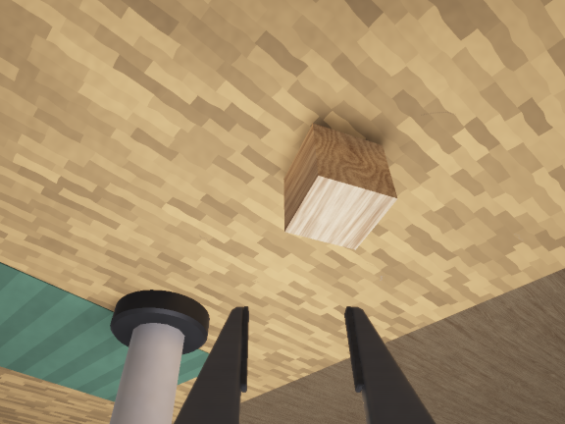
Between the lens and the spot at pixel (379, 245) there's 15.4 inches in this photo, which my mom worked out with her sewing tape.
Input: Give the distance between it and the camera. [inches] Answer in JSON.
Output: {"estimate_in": 15.4}
